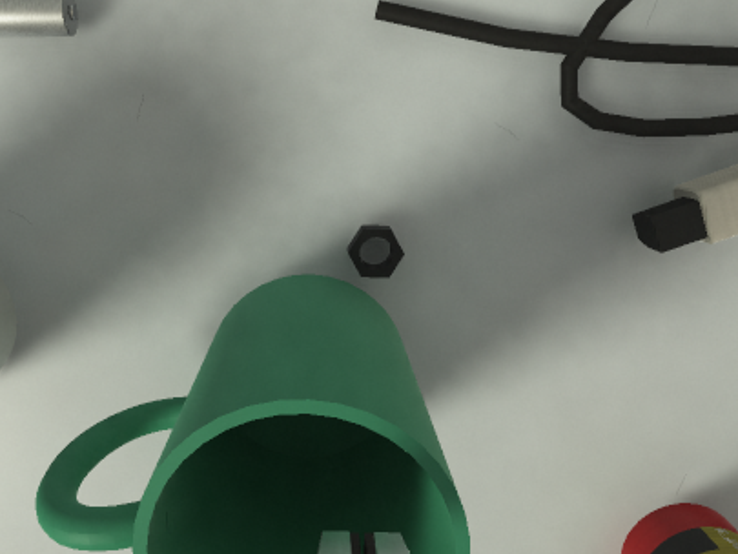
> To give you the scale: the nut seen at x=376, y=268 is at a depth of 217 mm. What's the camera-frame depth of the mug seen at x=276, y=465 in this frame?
The depth is 223 mm.
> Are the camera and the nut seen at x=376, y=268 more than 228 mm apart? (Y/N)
N
